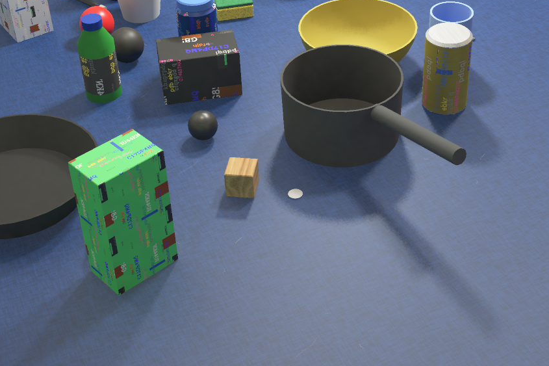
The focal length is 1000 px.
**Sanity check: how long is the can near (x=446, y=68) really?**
Estimated 0.13 meters.

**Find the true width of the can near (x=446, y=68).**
Probably around 0.06 meters.

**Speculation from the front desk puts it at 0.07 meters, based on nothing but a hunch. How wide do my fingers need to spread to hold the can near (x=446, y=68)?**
About 0.06 meters.

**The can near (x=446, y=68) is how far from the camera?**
The camera is 1.41 meters from the can near (x=446, y=68).

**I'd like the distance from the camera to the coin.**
About 1.34 meters from the camera.

